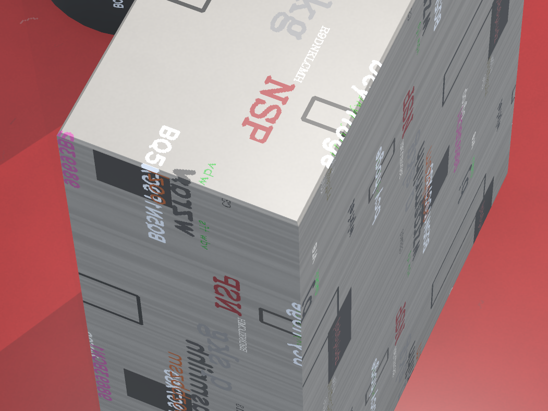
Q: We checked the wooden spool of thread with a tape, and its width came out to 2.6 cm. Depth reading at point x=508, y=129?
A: 89.1 cm
